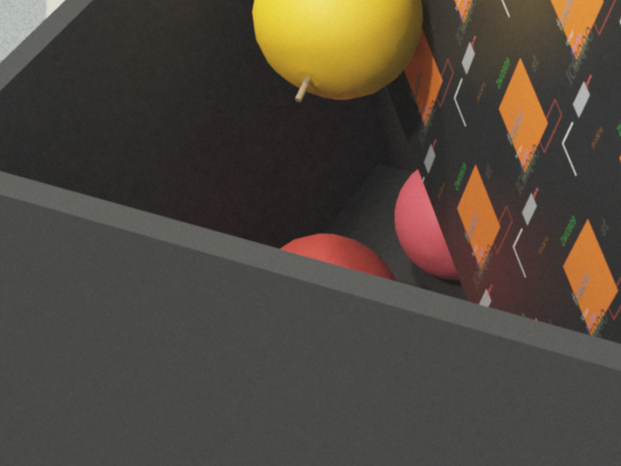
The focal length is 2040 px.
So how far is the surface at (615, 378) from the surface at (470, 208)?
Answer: 20.6 cm
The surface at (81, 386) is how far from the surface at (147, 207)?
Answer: 12.2 cm
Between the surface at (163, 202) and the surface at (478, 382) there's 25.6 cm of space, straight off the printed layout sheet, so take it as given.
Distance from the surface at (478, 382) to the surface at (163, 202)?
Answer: 25.6 cm
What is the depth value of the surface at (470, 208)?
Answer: 78 cm
